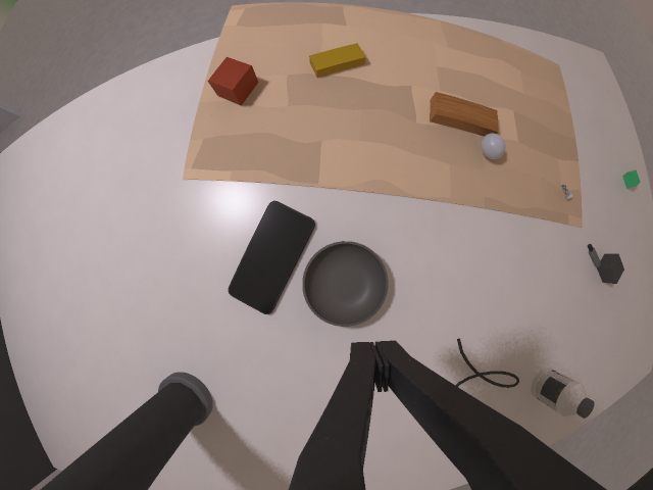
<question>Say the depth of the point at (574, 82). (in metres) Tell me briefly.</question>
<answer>Approximately 0.4 metres.</answer>
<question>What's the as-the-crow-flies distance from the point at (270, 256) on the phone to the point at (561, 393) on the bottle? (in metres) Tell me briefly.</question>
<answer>It's about 0.49 metres.</answer>
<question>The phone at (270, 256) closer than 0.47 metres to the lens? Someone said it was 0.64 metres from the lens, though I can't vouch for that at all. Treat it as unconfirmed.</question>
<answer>yes</answer>
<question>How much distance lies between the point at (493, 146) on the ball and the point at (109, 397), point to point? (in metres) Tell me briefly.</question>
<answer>roughly 0.77 metres</answer>
